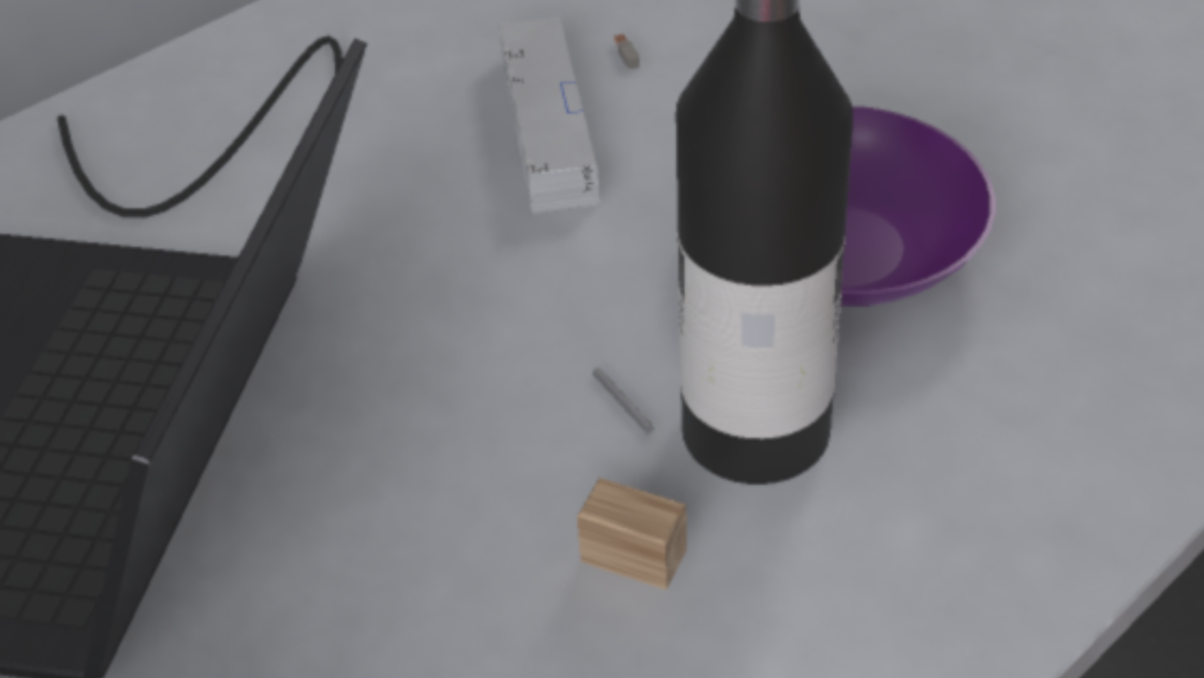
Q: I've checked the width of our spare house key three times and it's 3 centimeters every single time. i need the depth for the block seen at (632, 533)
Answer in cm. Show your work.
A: Actual size ≈ 6.2 cm
Edges: (577, 515), (686, 550)
Size in the image = √((686 − 577)² + (550 − 515)²) = 114 px
Focal length ≈ 1630 px
Depth = focal length × actual size / size in the image = 1630 × 6.2 / 114 = 88.6 cm
